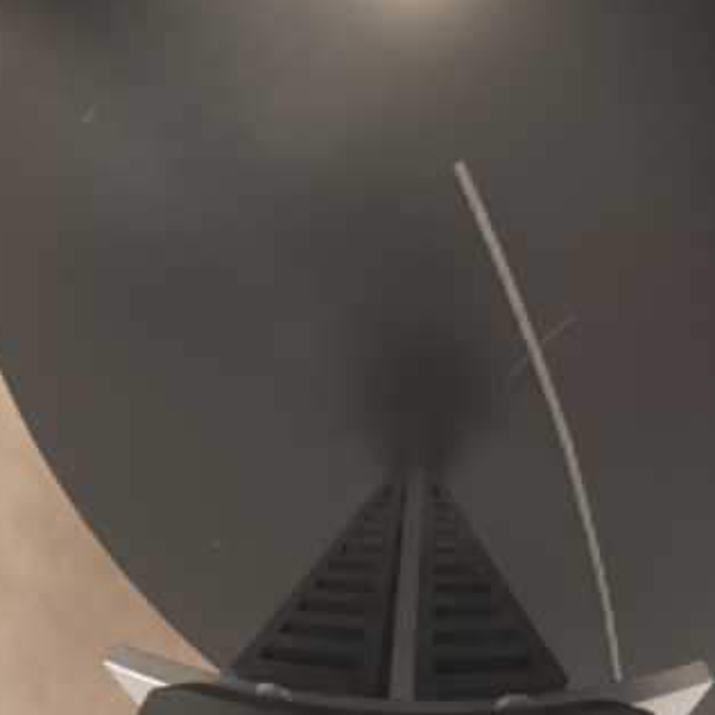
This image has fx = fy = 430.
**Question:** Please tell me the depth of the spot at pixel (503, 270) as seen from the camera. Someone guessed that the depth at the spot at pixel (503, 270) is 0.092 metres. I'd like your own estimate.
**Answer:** approx. 0.106 metres

